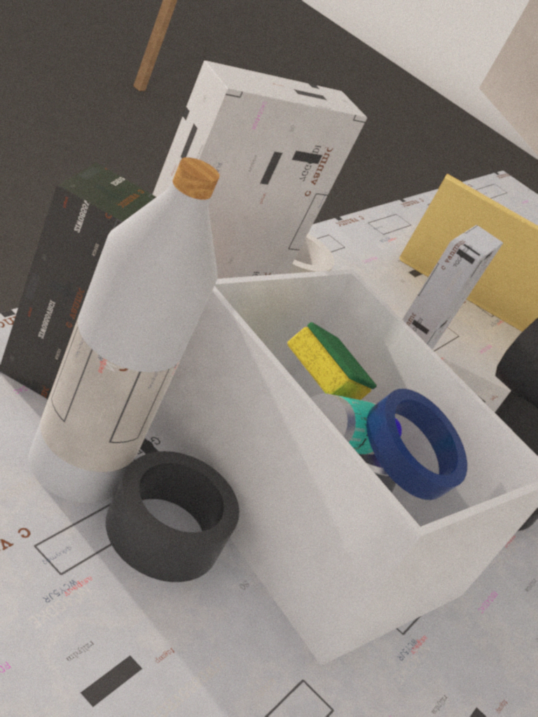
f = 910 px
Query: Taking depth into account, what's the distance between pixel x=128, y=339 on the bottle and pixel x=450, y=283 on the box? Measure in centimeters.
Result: 51.5
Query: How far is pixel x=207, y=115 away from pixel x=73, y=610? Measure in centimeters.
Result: 49.5
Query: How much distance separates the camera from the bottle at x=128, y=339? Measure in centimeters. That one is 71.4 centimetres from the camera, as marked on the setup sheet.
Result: 71.4
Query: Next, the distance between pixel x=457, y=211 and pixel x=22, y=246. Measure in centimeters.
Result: 164.2
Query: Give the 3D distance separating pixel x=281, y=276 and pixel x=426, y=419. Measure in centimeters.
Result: 20.3
